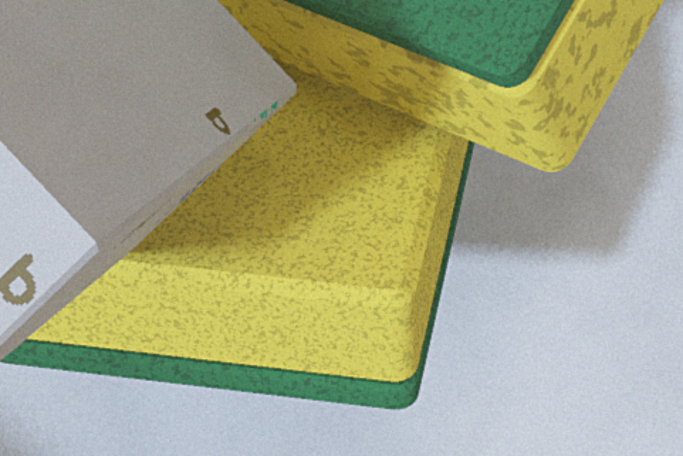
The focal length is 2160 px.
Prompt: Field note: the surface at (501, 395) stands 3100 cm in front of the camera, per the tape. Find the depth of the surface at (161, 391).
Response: 42.4 cm

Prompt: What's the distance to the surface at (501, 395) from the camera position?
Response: That 3100 cm doesn't fit this picture. I'd estimate 42.8 cm.

